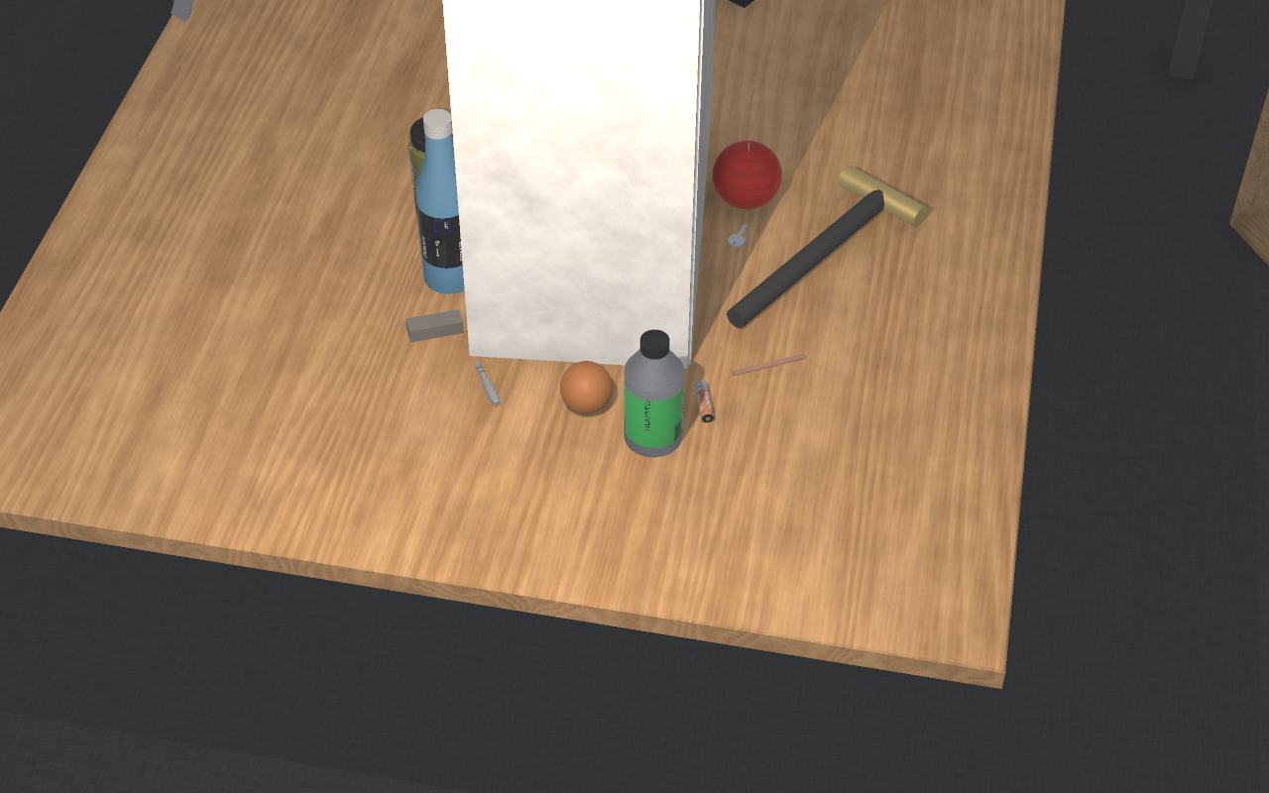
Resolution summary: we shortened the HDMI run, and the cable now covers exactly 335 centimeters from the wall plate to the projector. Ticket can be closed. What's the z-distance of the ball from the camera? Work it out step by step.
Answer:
Actual size ≈ 5.4 cm
Opposite edges: (560, 387), (612, 387)
Apparent size = 612 − 560 = 52 px
Focal length ≈ 2060 px
Distance = focal length × actual size / apparent size = 2060 × 5.4 / 52 = 213.9 cm
